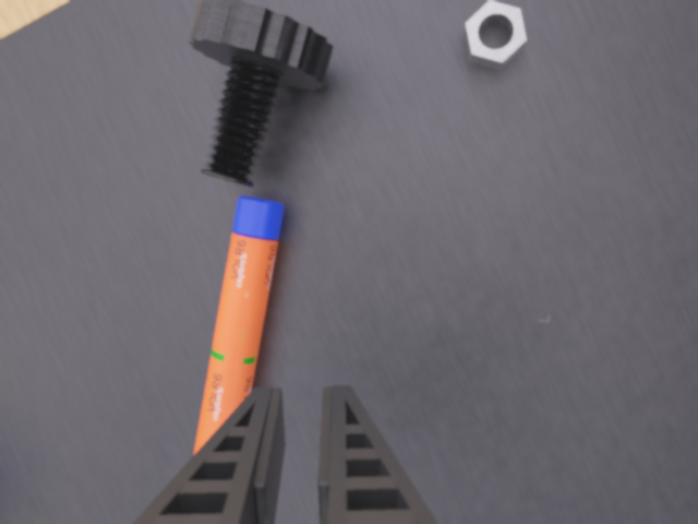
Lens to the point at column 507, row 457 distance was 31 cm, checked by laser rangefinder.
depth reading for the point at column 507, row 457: 31 cm
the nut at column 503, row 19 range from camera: 29 cm
